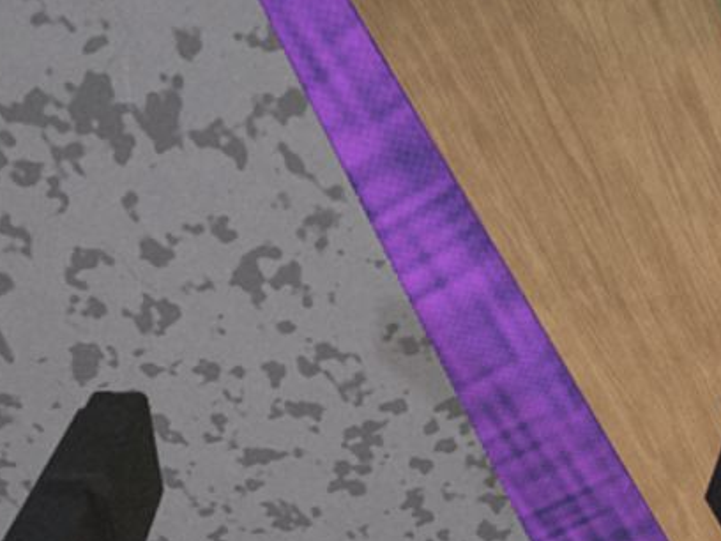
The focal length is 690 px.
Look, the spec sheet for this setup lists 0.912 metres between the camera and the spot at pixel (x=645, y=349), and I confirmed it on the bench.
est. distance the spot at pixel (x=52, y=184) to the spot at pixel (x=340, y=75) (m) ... 0.06
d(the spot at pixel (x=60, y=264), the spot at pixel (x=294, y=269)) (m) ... 0.048
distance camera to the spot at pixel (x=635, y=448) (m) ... 0.984
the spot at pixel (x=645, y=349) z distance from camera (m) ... 0.912
